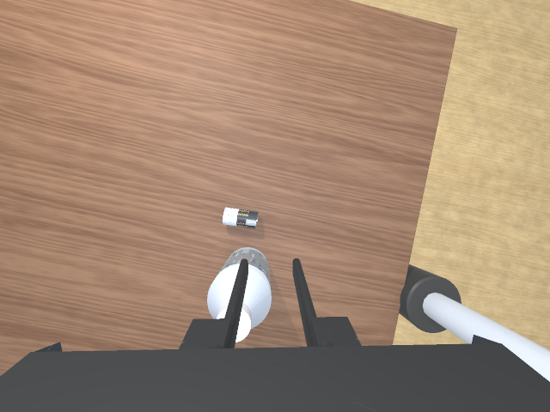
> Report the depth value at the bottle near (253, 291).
23 centimeters
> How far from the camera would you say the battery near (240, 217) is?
34 centimeters
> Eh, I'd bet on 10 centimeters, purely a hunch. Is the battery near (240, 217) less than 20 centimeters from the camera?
nope
